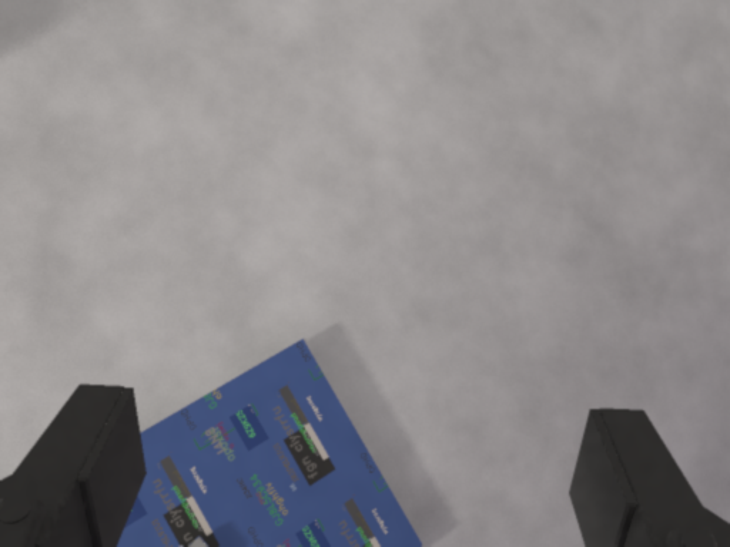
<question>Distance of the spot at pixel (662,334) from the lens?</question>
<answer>The spot at pixel (662,334) is at a depth of 435 millimeters.</answer>
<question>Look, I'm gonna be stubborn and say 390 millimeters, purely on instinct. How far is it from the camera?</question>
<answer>In camera coordinates, the spot at pixel (662,334) has a depth of 435 millimeters.</answer>
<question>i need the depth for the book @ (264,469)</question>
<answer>The distance from the camera to the book @ (264,469) is 353 millimeters.</answer>
